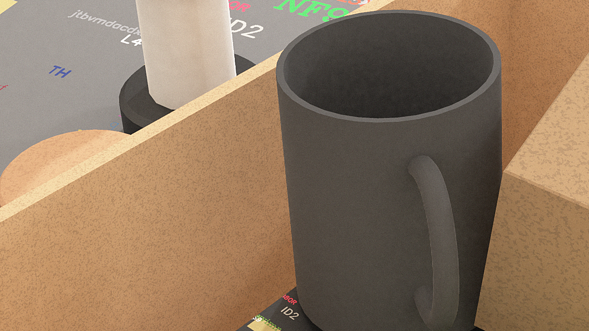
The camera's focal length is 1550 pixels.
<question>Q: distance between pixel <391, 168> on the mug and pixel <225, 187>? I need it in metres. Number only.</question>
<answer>0.14</answer>
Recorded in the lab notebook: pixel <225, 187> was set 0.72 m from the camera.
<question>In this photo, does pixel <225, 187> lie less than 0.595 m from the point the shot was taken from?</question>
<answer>No.</answer>
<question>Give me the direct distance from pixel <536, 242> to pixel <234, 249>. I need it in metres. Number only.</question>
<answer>0.195</answer>
